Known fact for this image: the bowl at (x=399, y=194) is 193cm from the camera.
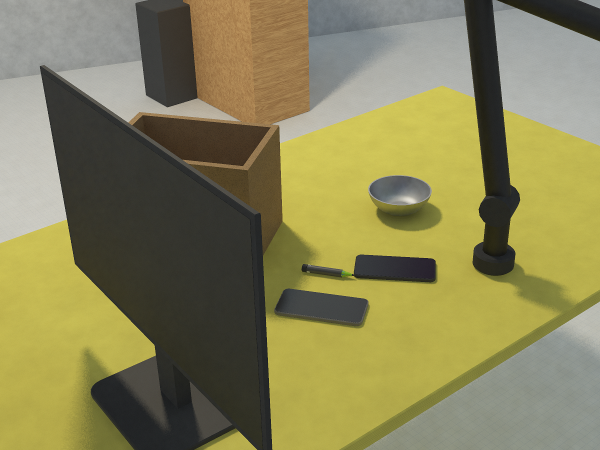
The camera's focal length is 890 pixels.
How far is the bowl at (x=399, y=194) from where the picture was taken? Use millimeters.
1930
